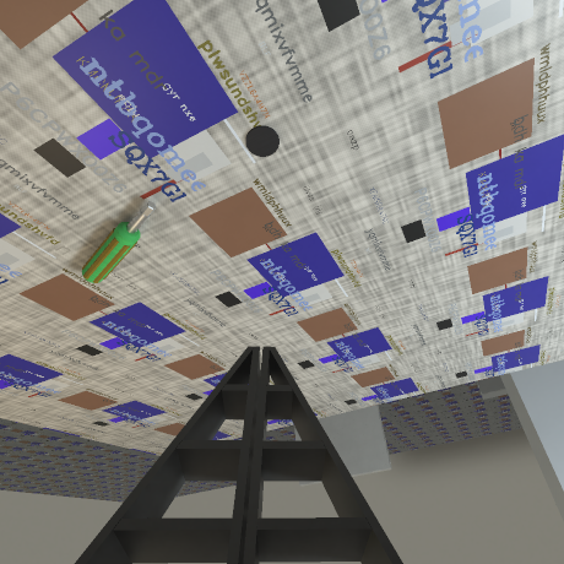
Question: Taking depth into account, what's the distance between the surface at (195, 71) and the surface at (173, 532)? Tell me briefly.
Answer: approx 24.3 centimetres

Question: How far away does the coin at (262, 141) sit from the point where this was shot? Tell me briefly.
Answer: Maybe 26.9 centimetres.

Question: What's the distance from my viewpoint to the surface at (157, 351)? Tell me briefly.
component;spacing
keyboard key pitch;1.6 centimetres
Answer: The camera is 51.2 centimetres from the surface at (157, 351).

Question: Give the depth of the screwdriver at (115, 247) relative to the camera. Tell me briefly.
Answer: Maybe 32.1 centimetres.

